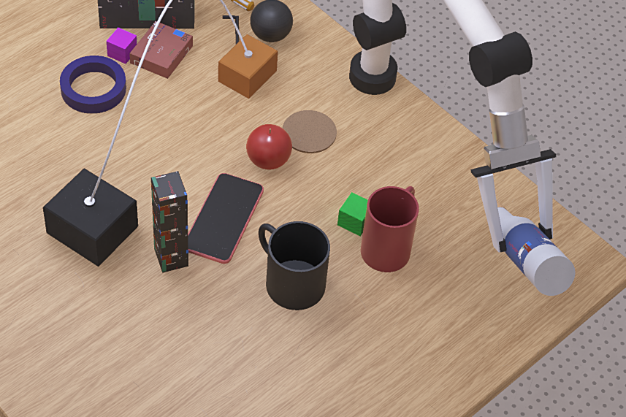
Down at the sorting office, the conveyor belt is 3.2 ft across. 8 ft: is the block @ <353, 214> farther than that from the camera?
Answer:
no
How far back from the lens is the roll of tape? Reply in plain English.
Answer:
About 7.4 ft from the camera.
